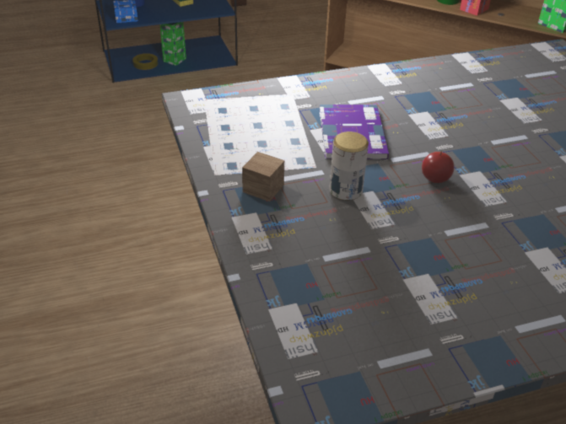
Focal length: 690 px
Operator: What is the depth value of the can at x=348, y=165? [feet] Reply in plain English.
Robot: 4.2ft.
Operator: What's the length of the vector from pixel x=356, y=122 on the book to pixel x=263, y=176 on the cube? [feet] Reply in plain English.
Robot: Roughly 1.1ft in a straight line.
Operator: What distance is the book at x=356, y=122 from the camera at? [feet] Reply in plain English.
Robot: About 5ft from the camera.
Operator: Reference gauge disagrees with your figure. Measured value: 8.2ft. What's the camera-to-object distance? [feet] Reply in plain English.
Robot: 8.2ft from the camera.
